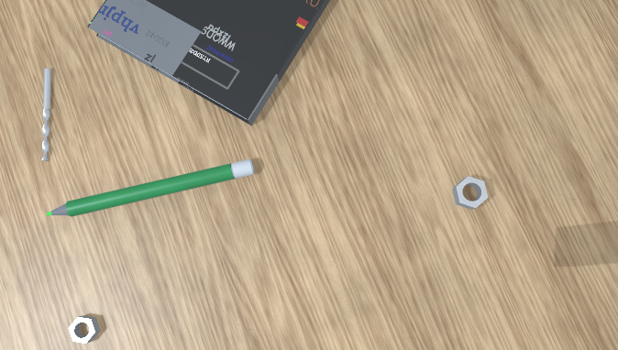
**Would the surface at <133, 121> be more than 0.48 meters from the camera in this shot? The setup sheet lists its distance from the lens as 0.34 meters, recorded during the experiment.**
no

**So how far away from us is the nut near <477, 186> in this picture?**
0.32 meters

